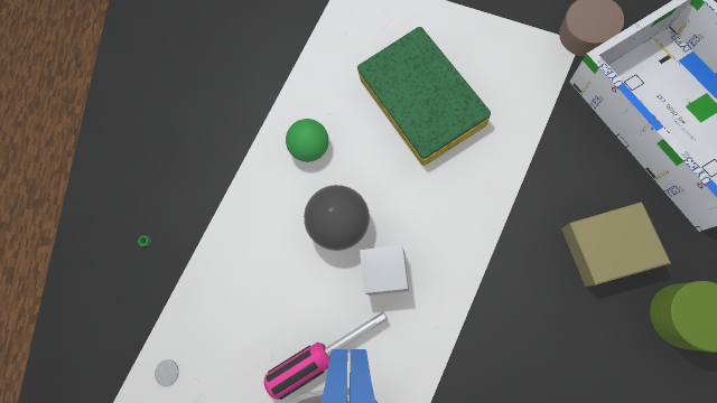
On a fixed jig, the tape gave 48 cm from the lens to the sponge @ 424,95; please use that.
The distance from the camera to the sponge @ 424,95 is 48 cm.
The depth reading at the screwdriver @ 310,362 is 43.1 cm.
